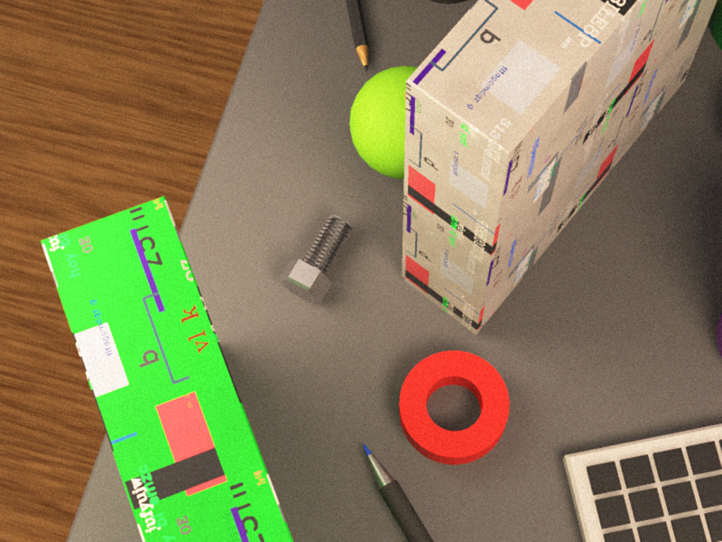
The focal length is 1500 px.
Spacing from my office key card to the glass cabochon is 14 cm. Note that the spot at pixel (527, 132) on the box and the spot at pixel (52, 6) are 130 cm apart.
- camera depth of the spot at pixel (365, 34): 99.2 cm.
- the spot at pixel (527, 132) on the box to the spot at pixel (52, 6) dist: 130 cm.
